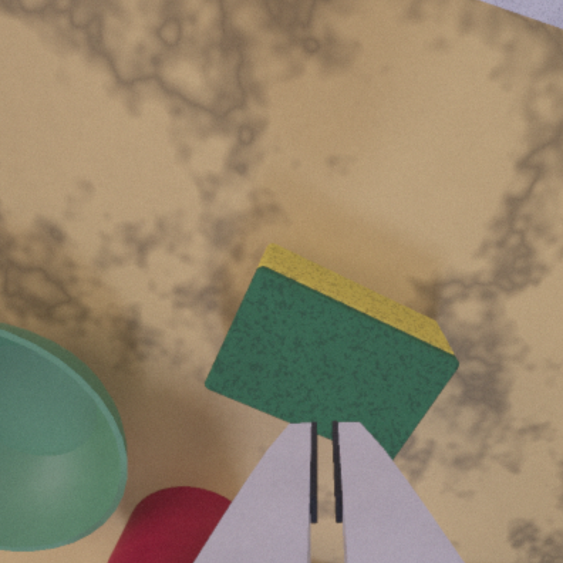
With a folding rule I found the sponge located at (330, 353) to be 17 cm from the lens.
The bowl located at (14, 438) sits 24 cm from the camera.
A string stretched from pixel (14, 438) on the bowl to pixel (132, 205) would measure 14 cm.
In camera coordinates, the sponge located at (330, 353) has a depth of 17 cm.
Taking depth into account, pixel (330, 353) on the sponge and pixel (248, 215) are 7 cm apart.
